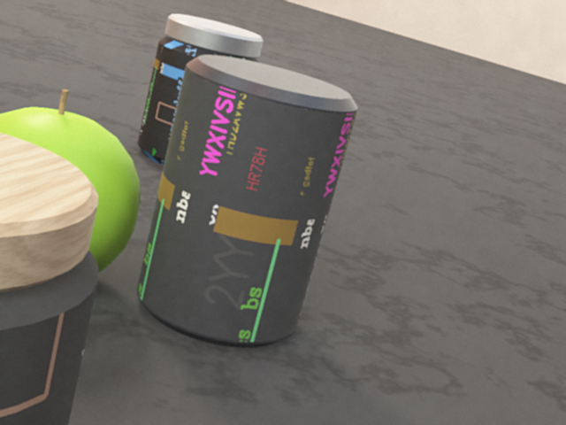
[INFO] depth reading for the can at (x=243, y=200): 0.343m
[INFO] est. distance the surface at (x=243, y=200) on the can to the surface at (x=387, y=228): 0.278m
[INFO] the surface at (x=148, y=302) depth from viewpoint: 0.371m
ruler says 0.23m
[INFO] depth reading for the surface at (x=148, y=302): 0.23m
